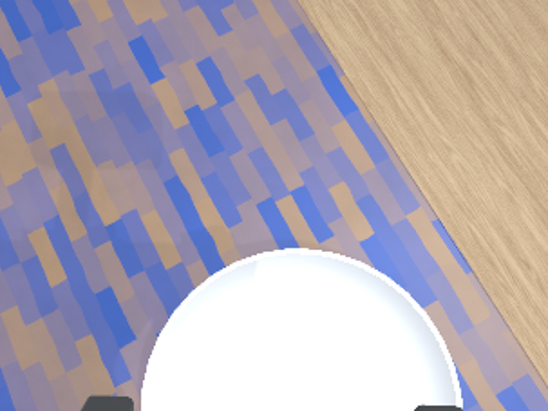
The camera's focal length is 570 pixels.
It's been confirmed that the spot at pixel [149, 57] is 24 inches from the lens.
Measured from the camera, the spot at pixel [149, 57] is 24 inches away.
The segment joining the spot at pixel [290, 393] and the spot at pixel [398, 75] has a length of 65 inches.
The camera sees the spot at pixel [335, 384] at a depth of 20 inches.
